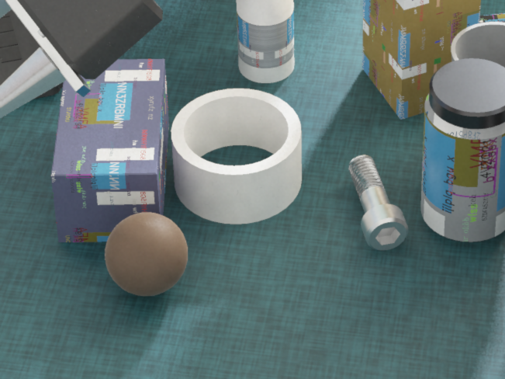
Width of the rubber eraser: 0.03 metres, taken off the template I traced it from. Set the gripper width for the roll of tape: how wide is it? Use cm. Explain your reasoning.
Distance from the camera ≈ 137.7 cm
Edge pixels: (173, 158), (301, 154)
Apparent size = √((301 − 173)² + (158 − 154)²) = 128 px
Focal length ≈ 1920 px
Real size = distance from the camera × apparent size ÷ focal length = 137.7 × 128 ÷ 1920 = 9.2 cm
